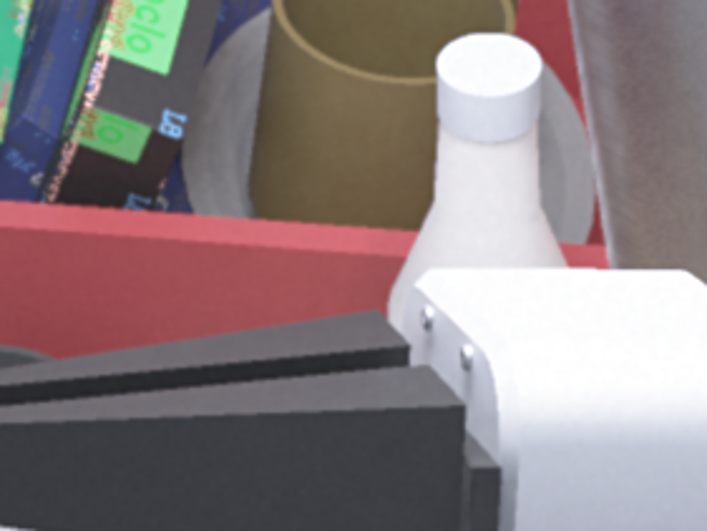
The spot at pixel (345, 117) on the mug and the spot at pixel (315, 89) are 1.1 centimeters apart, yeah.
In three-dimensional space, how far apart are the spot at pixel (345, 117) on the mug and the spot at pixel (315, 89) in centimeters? 1.1 centimeters
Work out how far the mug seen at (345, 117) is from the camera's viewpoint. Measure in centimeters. 89.1 centimeters
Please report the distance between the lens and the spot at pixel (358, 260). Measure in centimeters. 85.7 centimeters
